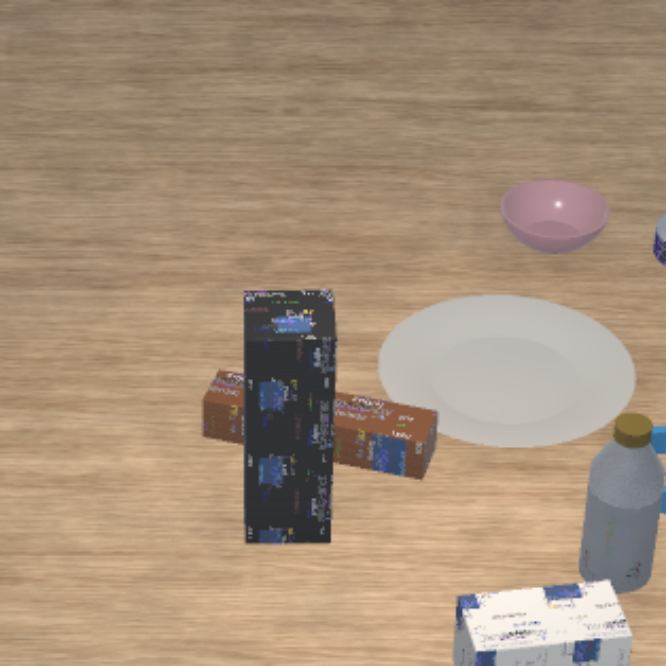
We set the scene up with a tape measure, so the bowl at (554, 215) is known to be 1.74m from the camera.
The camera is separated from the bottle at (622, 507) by 1.39m.
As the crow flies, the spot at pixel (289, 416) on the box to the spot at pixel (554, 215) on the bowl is 0.42m.
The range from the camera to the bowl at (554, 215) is 1.74m.
